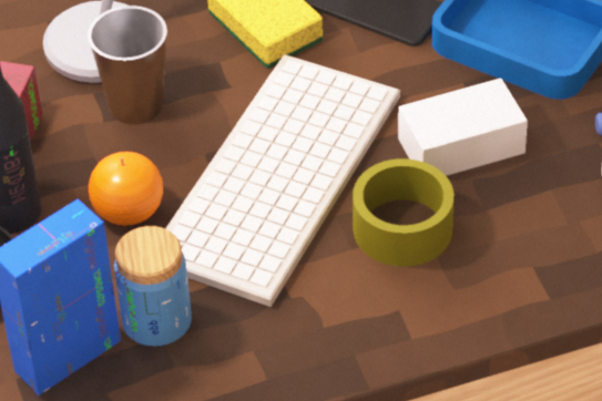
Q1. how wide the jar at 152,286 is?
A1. 0.06 m

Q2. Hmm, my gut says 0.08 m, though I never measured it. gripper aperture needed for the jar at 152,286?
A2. 0.06 m

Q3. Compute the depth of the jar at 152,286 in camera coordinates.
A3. 1.87 m

